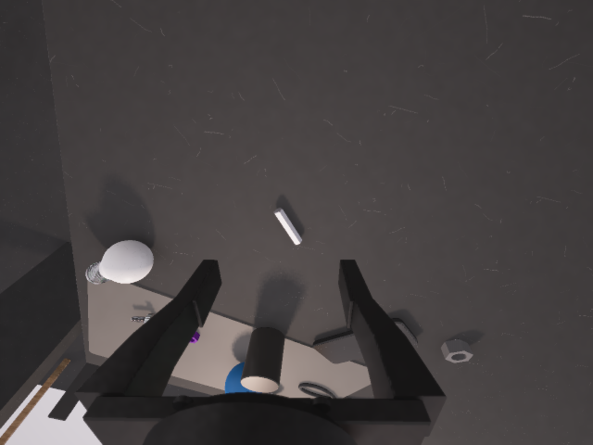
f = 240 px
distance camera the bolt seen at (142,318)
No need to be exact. 14in
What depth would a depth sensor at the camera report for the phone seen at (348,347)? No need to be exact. 14in
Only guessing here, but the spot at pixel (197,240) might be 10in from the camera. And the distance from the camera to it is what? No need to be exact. 11in
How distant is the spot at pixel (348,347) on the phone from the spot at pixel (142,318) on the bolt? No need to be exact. 12in
